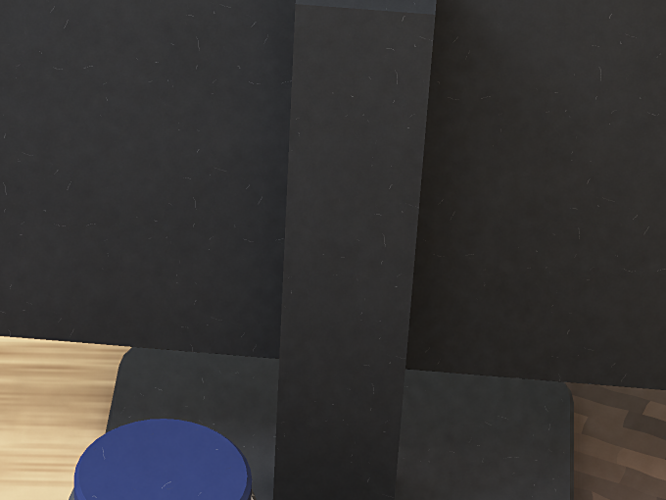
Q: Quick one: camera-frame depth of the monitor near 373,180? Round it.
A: Close to 110cm.
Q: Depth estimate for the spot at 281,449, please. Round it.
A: Roughly 119cm.
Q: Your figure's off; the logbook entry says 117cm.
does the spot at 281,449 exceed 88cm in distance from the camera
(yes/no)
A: Yes
